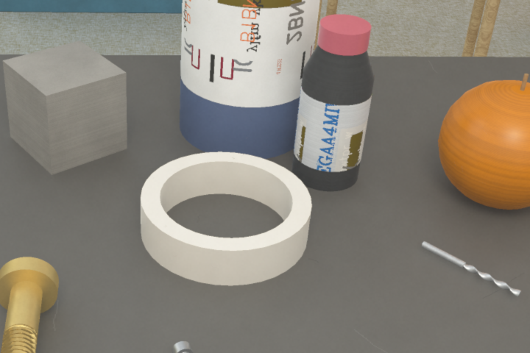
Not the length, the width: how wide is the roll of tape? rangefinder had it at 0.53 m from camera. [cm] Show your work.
Distance ≈ 53.0 cm (from the question)
Opposite edges: (140, 218), (309, 218)
Size in pixels = 309 - 140 = 169 px
Focal length ≈ 840 px
Physical size = distance * size in pixels / focal length = 53.0 * 169 / 840 = 10.7 cm
